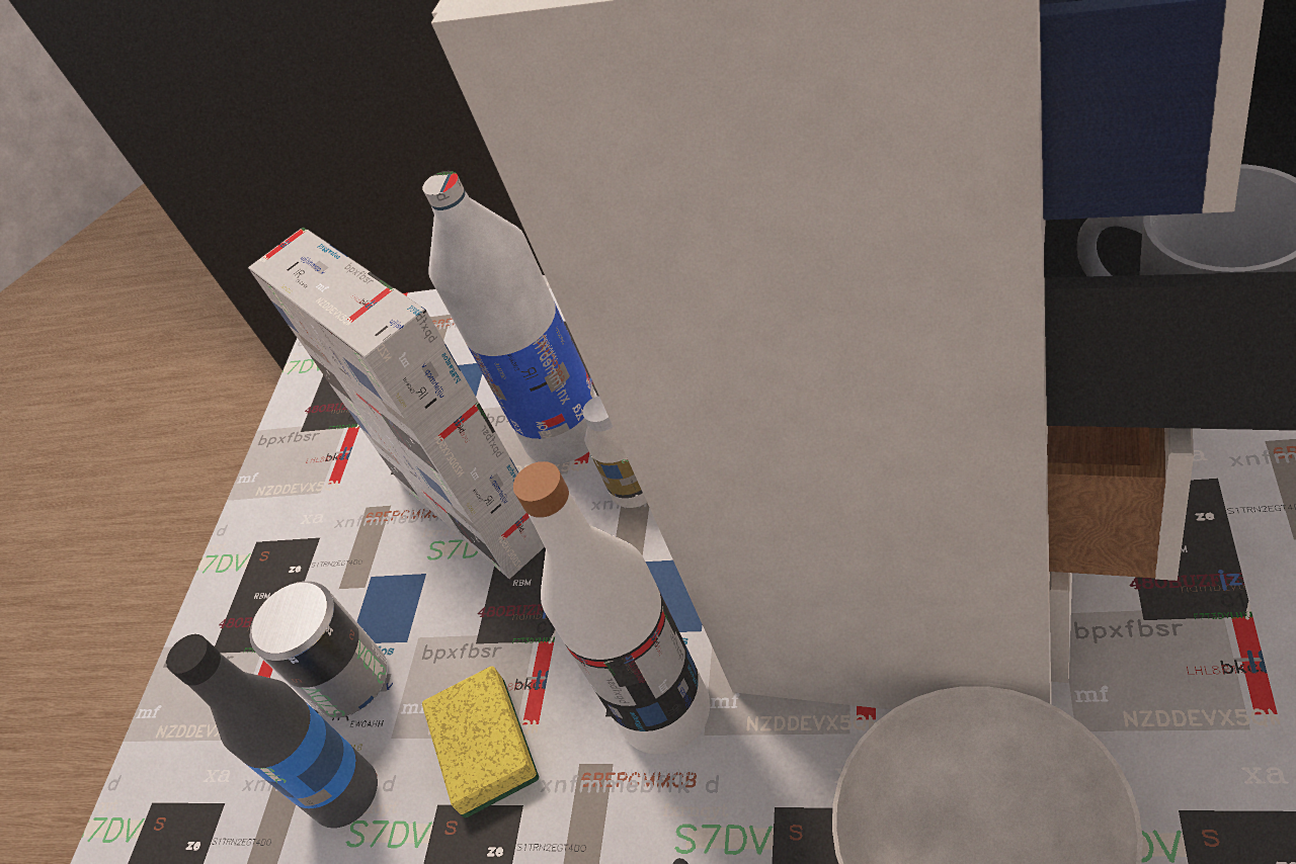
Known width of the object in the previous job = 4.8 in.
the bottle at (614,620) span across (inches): 2.8
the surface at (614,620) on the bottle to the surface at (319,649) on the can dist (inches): 11.8
